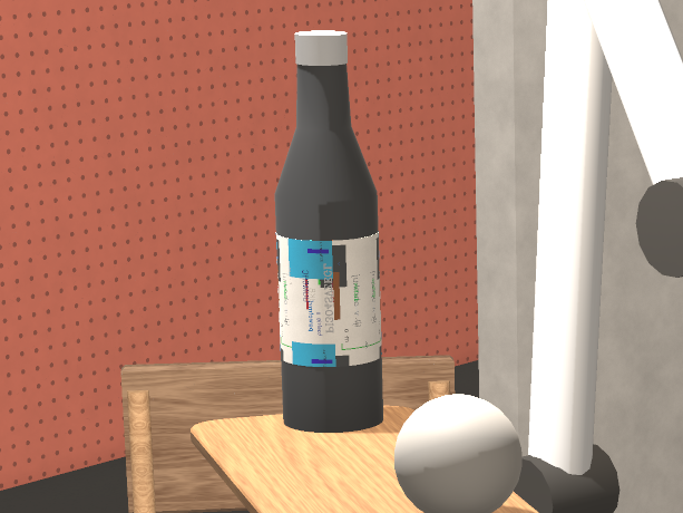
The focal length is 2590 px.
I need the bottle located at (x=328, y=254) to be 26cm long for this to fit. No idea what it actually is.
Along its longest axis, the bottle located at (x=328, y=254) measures 23cm.
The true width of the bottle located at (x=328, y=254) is 6cm.
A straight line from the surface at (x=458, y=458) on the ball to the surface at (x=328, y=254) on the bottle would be 24cm long.
